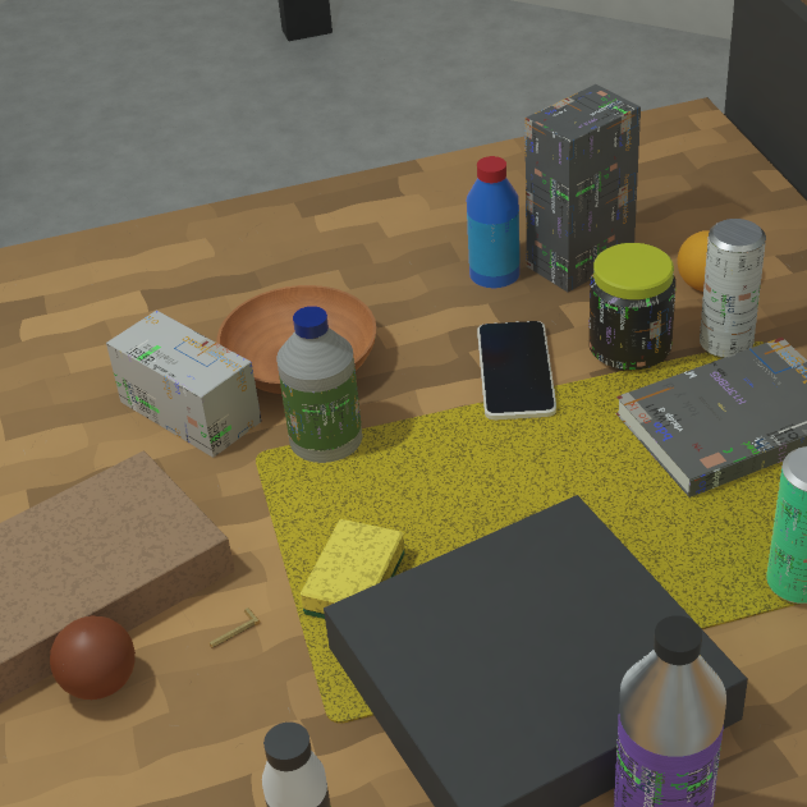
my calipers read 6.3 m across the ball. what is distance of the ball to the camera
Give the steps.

6.3 m can't be right, so I'll go by the picture.
Real size ≈ 6.3 cm
Edges: (50, 658), (134, 658)
Apparent size = 134 - 50 = 84 px
Focal length ≈ 1480 px
Distance from the camera = focal length × real size / apparent size = 1480 × 6.3 / 84 = 111.0 cm
